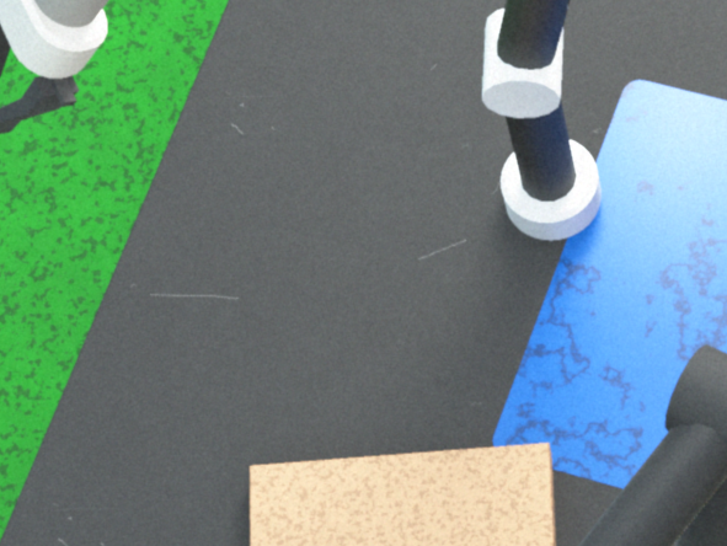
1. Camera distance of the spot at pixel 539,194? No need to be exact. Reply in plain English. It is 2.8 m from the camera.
The depth is 2.8 m.
